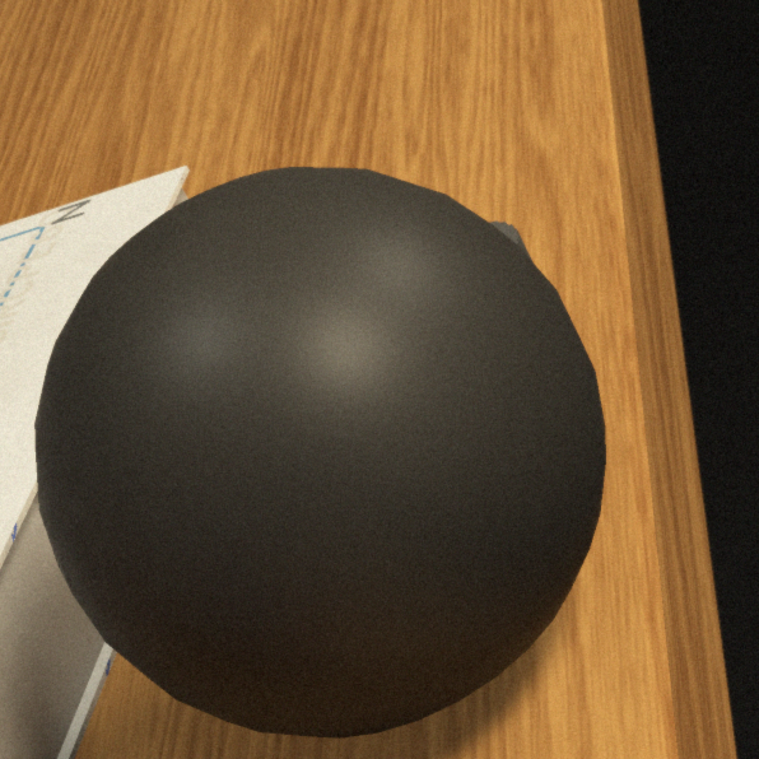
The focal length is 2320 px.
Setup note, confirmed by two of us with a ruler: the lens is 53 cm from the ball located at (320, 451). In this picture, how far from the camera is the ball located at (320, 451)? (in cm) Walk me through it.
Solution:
Depth = 53.0 cm (given)
Answer: 53.0 cm
